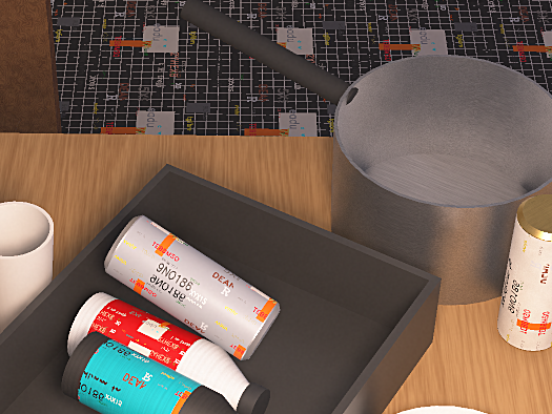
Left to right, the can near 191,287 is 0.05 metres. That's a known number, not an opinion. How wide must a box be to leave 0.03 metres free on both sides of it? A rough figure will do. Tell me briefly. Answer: That would be 0.11 metres.
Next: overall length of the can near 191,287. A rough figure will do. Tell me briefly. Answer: Along its longest axis, the can near 191,287 measures 0.13 metres.
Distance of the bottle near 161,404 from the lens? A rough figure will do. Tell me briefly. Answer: Measured from the camera, the bottle near 161,404 is 1.14 metres away.
